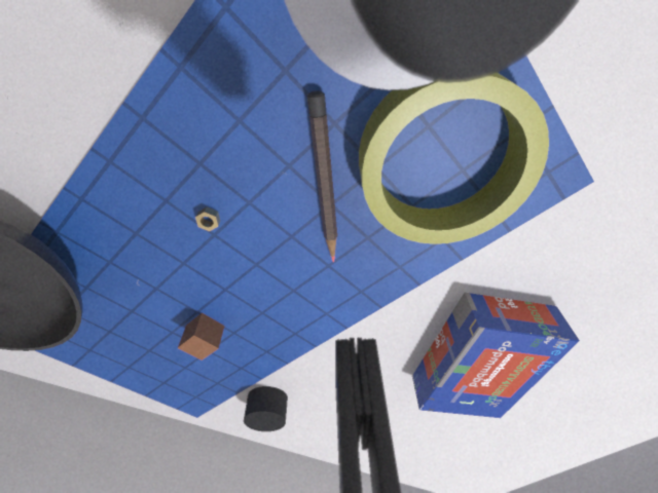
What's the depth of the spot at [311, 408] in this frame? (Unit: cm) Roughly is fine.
The spot at [311, 408] sits 39 cm from the camera.
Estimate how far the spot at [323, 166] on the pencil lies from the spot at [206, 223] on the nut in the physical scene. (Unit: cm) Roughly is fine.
Measured in 3D, the distance from the spot at [206, 223] on the nut to the spot at [323, 166] on the pencil is 9 cm.
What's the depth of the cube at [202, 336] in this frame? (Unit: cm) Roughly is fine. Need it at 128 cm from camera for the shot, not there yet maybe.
The distance from the camera to the cube at [202, 336] is 28 cm.
